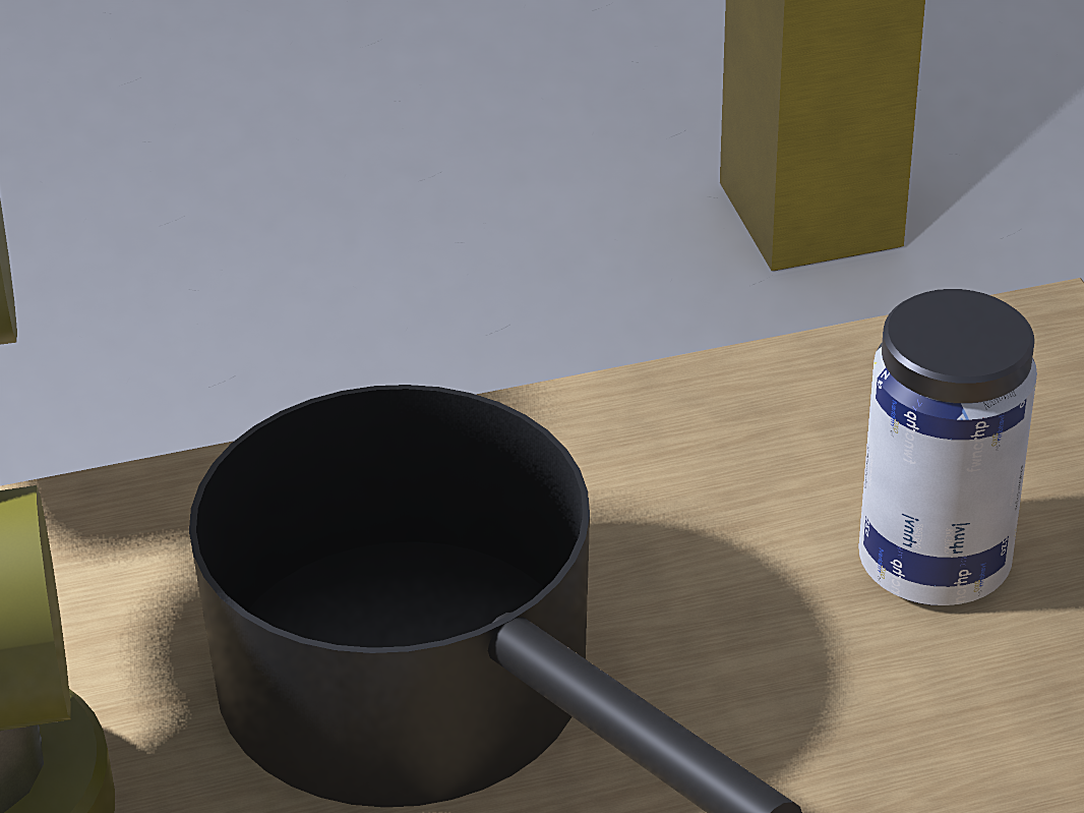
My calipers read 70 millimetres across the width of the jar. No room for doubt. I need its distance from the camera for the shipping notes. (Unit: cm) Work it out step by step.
True span ≈ 7.0 cm (your figure)
Endpoints: (868, 436), (1025, 457)
Apparent span = √((1025 − 868)² + (457 − 436)²) = 158 px
Focal length ≈ 2670 px
Depth = focal length × true span / apparent span = 2670 × 7.0 / 158 = 118.3 cm
